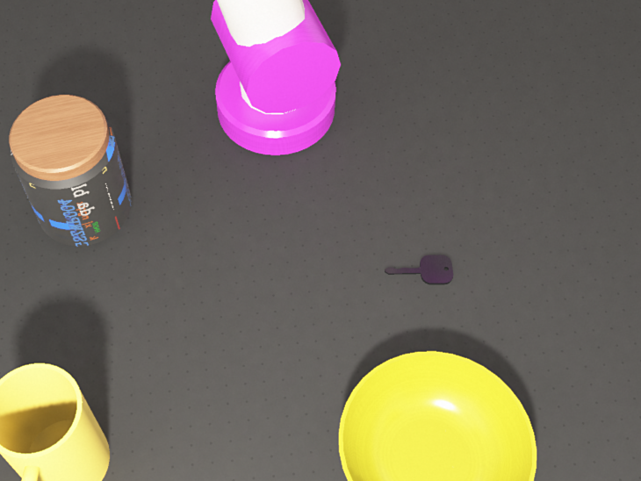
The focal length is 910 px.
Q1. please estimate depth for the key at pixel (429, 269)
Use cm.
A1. 79.4 cm.

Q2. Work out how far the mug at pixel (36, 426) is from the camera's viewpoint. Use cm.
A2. 69.9 cm.

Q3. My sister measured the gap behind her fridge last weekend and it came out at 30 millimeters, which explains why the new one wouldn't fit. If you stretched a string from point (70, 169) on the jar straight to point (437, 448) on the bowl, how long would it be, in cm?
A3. 35.7 cm.

